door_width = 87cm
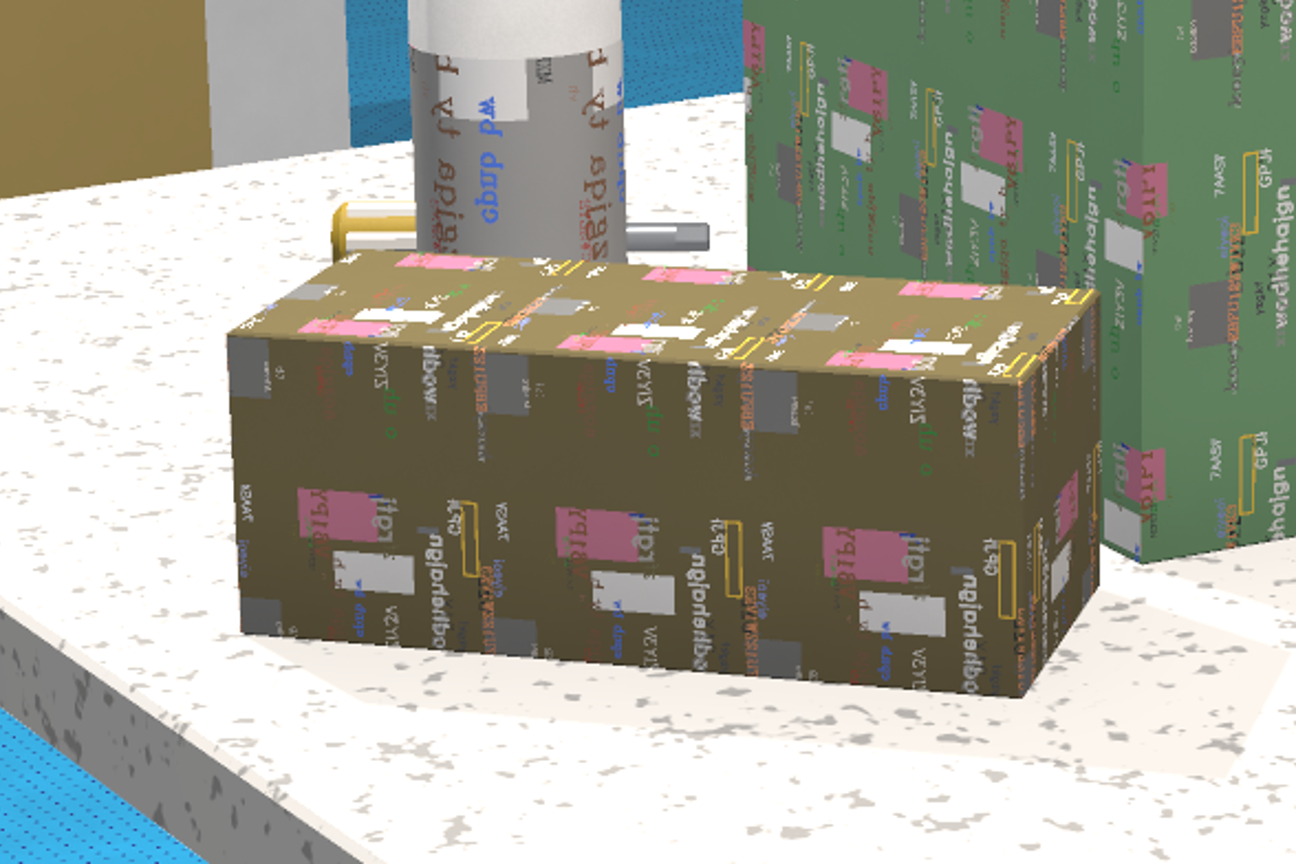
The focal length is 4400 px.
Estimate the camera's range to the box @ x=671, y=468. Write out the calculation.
True size ≈ 19.9 cm
Edges: (232, 447), (1097, 496)
Size in pixels = √((1097 - 232)² + (496 - 447)²) = 866 px
Distance = focal length · true size / size in pixels = 4400 · 19.9 / 866 = 101.1 cm
